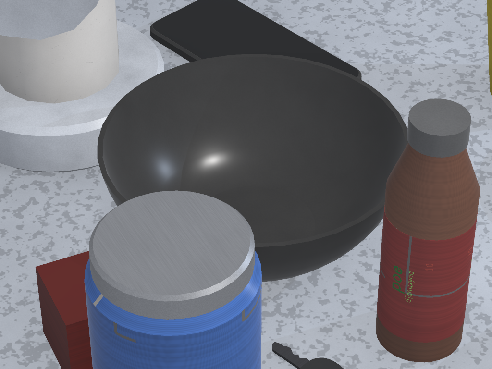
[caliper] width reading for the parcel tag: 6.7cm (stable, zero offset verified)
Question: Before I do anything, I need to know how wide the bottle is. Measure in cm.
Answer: 4.6 cm.

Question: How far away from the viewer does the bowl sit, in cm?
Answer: 91.6 cm.

